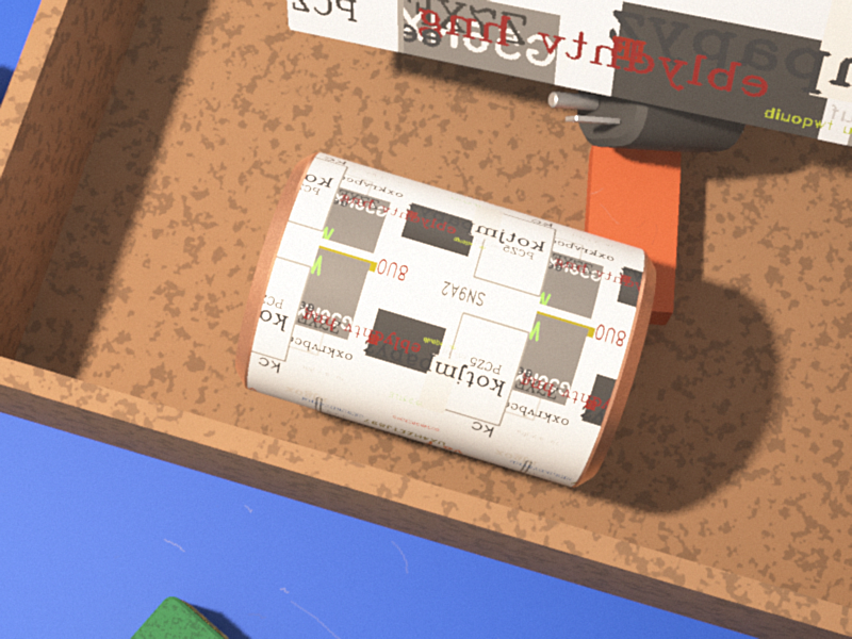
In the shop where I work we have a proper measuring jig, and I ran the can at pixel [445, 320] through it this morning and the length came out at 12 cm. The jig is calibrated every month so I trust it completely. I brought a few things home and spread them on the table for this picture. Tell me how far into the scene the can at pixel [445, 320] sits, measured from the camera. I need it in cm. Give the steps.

Physical span: about 12.0 cm (from the question)
Edges: (257, 263), (634, 376)
Apparent span = sqrt((634 - 257)^2 + (376 - 263)^2) = 394 px
Focal length: about 1650 px
Distance = focal length * physical span / apparent span = 1650 * 12.0 / 394 = 50.3 cm
